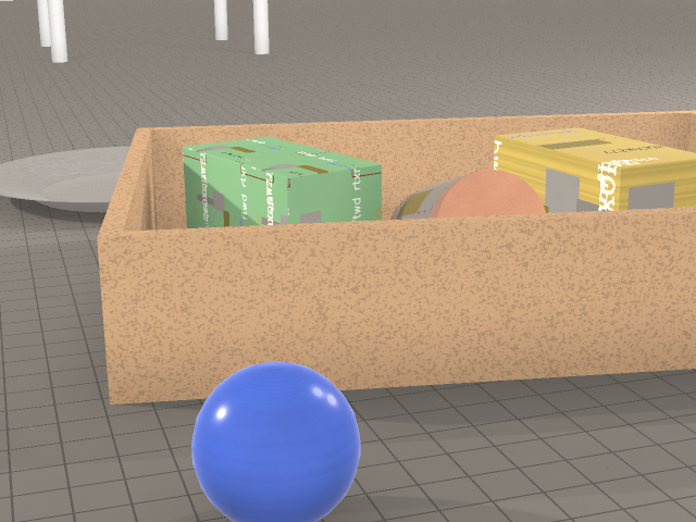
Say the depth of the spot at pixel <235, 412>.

~0.348 m

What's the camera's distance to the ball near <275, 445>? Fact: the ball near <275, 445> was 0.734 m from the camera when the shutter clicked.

0.734 m

